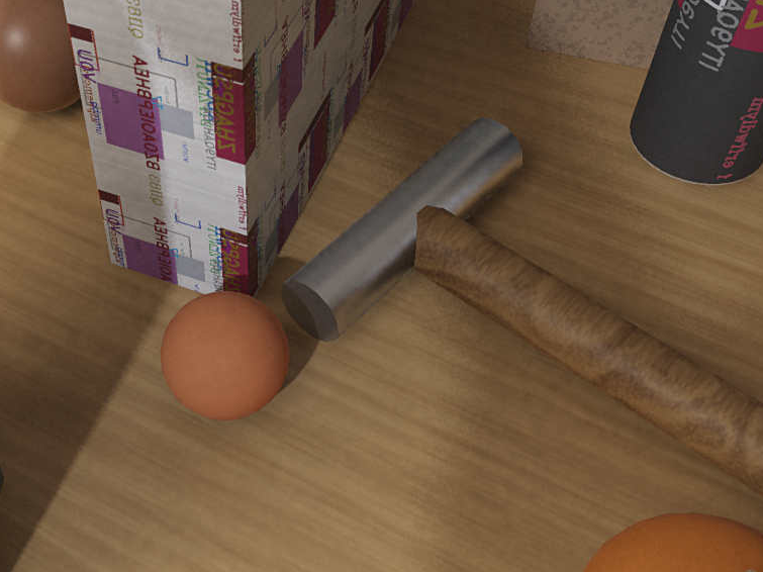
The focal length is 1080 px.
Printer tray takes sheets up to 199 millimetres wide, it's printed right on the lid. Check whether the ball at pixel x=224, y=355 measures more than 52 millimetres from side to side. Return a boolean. False
